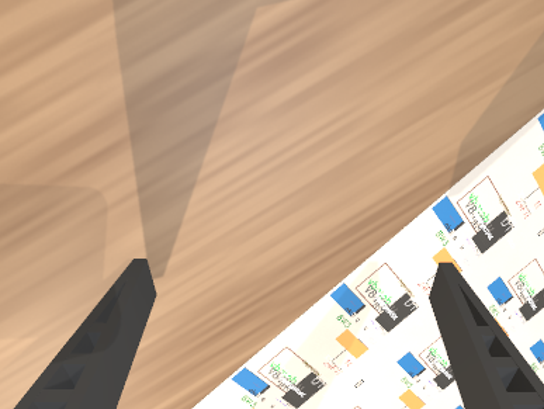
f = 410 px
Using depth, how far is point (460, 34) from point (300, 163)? roughly 0.069 metres
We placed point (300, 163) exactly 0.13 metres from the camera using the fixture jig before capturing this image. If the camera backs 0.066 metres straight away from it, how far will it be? 0.196 metres
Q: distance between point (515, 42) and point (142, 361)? roughly 0.165 metres
